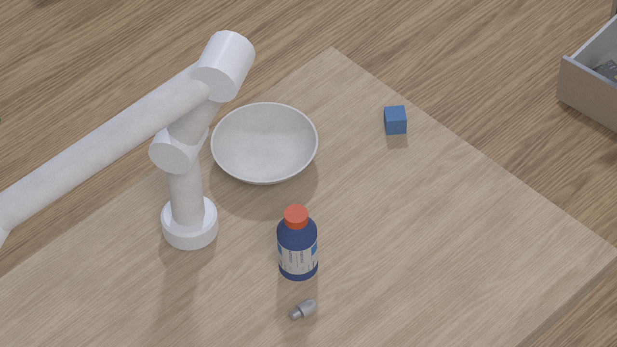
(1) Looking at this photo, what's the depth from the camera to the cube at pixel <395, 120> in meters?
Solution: The depth is 2.02m.
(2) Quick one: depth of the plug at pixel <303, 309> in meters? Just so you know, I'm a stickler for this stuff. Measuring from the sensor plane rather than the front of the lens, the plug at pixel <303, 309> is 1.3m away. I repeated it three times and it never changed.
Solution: That's 1.3m.
